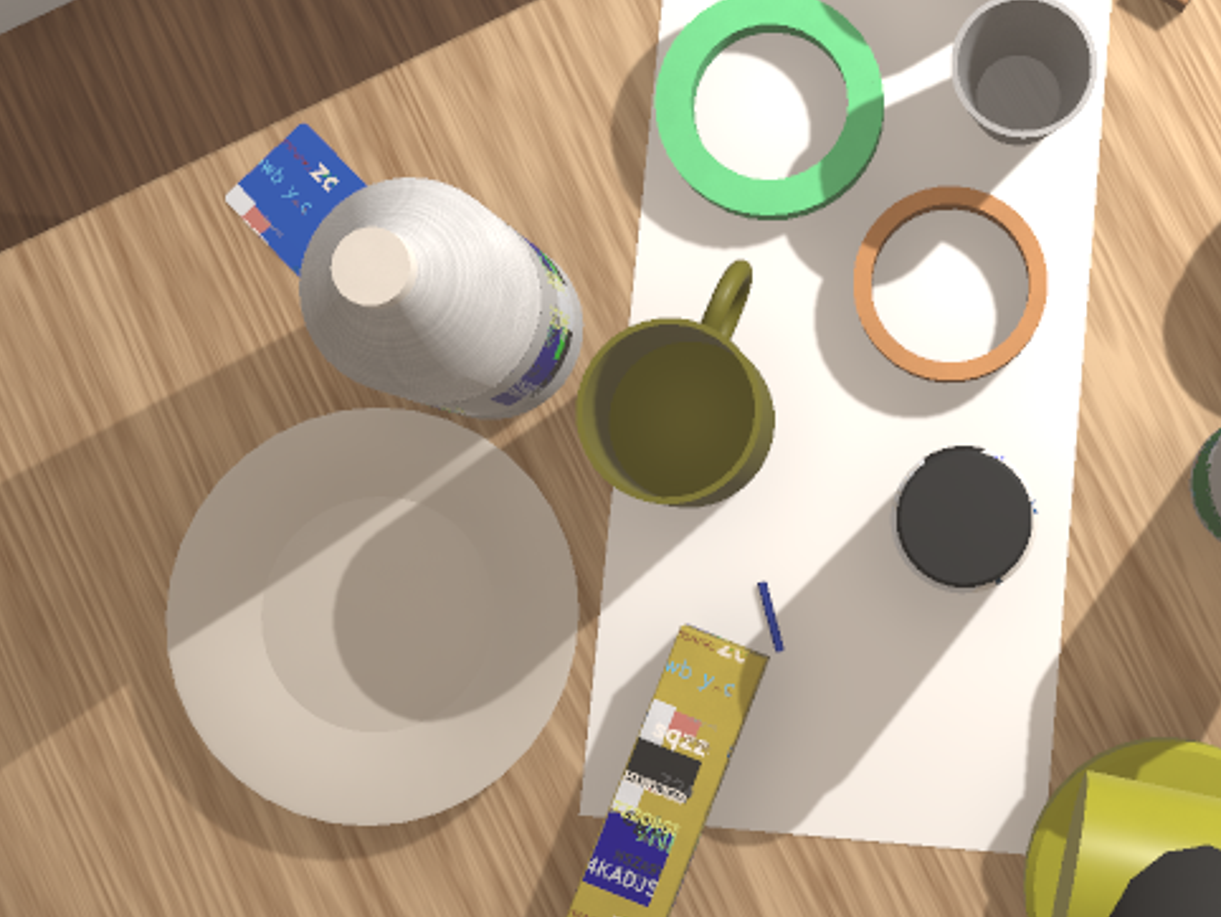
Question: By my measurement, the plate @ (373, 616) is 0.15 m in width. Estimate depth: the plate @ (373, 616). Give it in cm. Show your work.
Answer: Physical span ≈ 15.0 cm (your figure)
Opposite edges: (224, 764), (520, 468)
Span in the image = √((520 − 224)² + (764 − 468)²) = 419 px
Focal length ≈ 2940 px
Distance from the camera = focal length × physical span ÷ span in the image = 2940 × 15.0 ÷ 419 = 105.3 cm
